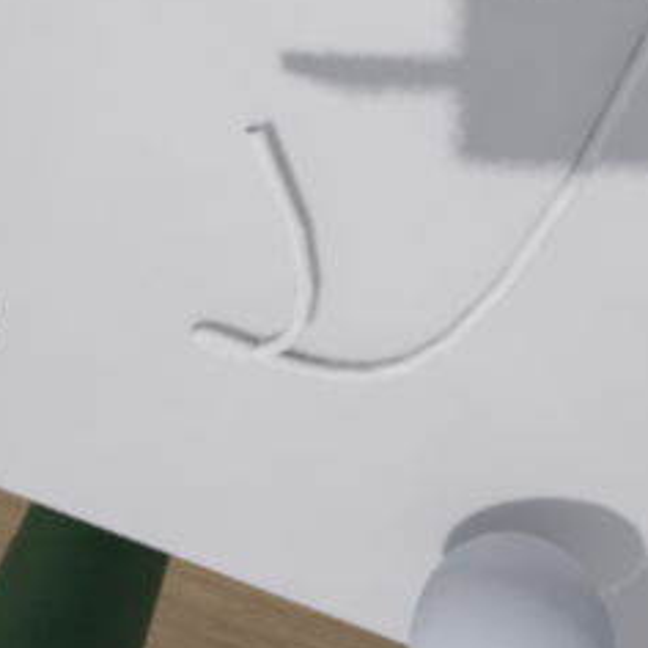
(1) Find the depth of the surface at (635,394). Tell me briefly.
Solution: 9.2 inches or so.
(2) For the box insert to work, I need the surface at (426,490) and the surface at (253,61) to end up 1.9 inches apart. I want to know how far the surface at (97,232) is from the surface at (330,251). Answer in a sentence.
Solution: They're about 2.3 inches apart.
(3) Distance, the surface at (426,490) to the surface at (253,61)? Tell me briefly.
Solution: roughly 6.5 inches
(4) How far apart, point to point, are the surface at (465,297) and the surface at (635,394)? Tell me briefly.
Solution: Close to 2.6 inches.
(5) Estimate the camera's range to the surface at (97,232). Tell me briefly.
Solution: Maybe 8.2 inches.
